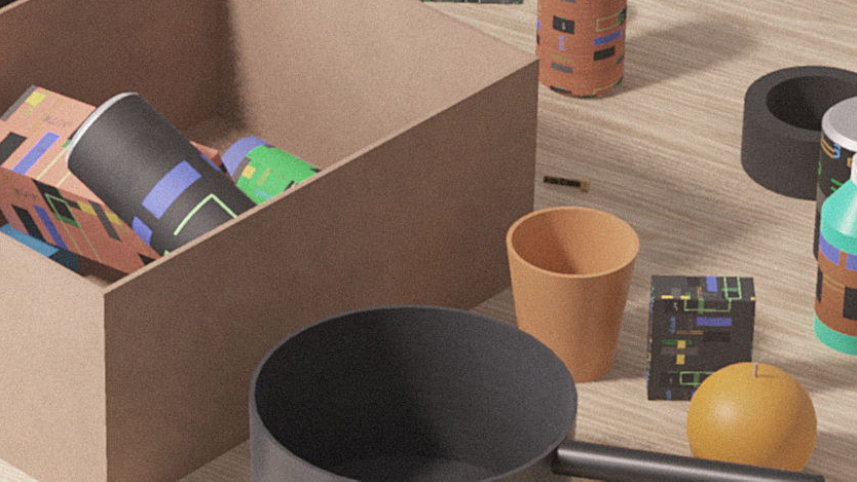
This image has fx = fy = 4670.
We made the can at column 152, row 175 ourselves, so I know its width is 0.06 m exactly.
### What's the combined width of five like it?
0.3 m

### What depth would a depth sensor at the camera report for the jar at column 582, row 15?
Roughly 3.08 m

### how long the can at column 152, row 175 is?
Roughly 0.1 m

